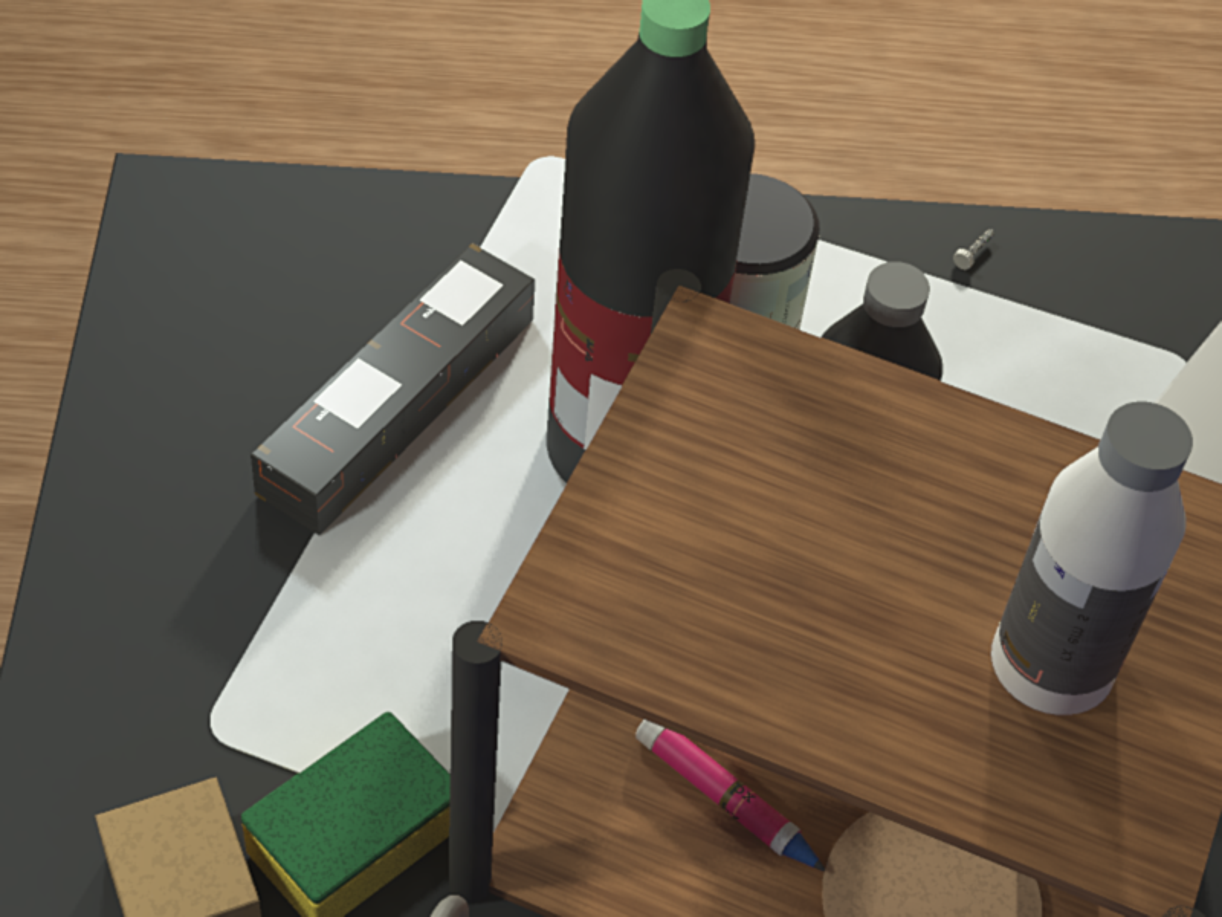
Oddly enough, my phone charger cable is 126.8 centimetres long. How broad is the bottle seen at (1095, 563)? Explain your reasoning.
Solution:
Distance ≈ 78.8 cm
Opposite edges: (1036, 528), (1159, 585)
Span in the image = √((1159 - 1036)² + (585 - 528)²) = 136 px
Focal length ≈ 2160 px
Real span = distance · span in the image / focal length = 78.8 · 136 / 2160 = 5.0 cm
